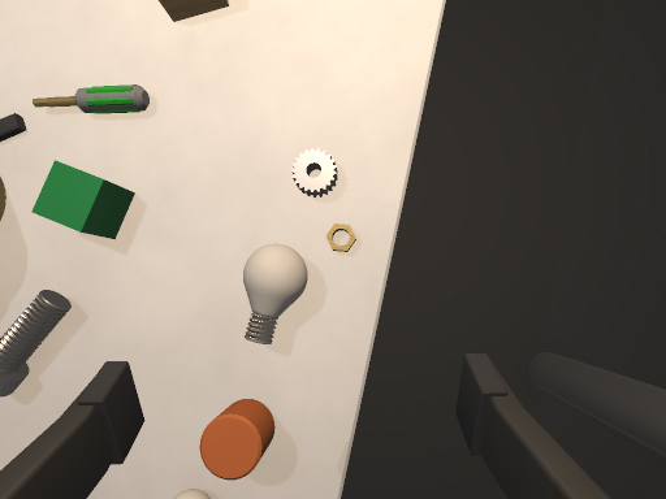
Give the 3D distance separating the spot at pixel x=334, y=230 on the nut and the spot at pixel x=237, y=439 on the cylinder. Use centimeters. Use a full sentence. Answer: Measured in 3D, the distance from the spot at pixel x=334, y=230 on the nut to the spot at pixel x=237, y=439 on the cylinder is 12.8 centimetres.
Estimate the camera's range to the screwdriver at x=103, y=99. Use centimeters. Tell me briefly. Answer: The screwdriver at x=103, y=99 is at a depth of 26.5 centimetres.
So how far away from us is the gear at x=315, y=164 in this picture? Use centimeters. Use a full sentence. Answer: Relative to the camera, the gear at x=315, y=164 sits at a depth of 25.5 centimetres.
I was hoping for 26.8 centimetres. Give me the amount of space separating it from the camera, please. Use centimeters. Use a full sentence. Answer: Measured from the camera, the gear at x=315, y=164 is 25.5 centimetres away.
